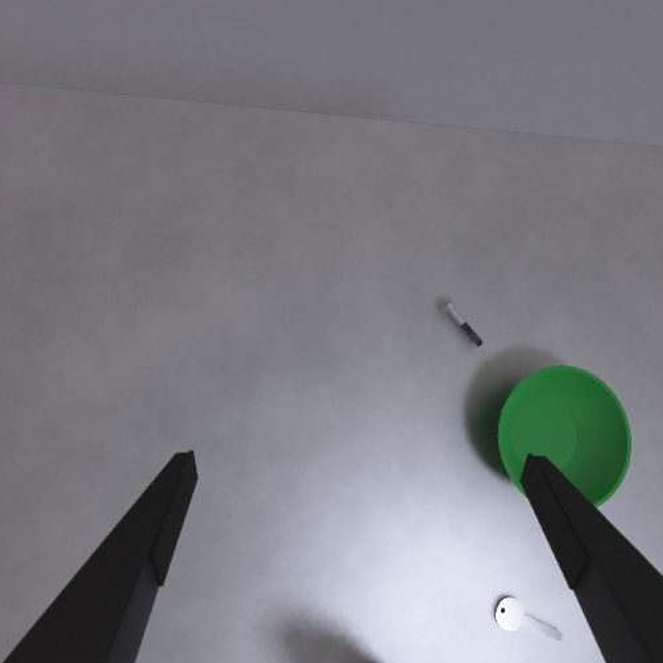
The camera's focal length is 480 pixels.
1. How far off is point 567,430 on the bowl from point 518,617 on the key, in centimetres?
14 cm.
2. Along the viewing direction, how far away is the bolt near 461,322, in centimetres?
37 cm.
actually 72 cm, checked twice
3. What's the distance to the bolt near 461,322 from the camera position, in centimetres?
72 cm.
